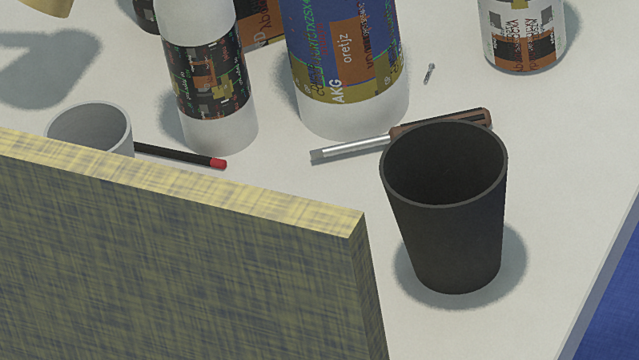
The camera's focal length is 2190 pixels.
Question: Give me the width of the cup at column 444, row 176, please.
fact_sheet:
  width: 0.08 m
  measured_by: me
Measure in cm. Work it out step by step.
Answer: Physical size = 8.0 cm (from the question)
No estimate is needed, so the answer is 8.0 cm.
